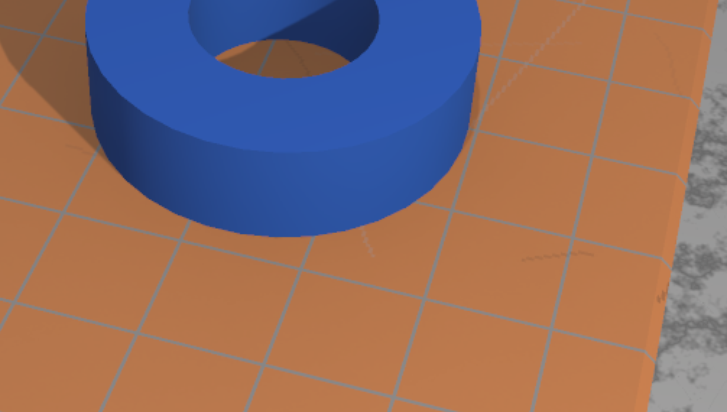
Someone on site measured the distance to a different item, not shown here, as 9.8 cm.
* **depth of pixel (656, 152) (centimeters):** 28.7
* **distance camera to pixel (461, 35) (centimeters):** 27.6
